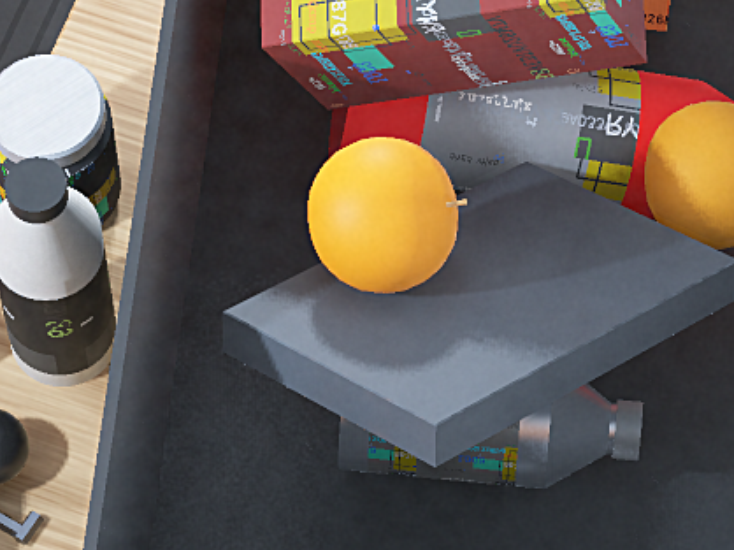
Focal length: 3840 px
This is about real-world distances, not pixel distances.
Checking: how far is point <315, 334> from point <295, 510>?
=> 0.6 ft
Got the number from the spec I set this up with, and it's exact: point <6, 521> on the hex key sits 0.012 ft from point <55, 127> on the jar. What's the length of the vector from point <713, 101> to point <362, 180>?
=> 0.8 ft
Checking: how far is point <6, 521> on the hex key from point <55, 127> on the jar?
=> I think there's been a mix-up: it looks like 0.7 ft, not 0.012 ft.
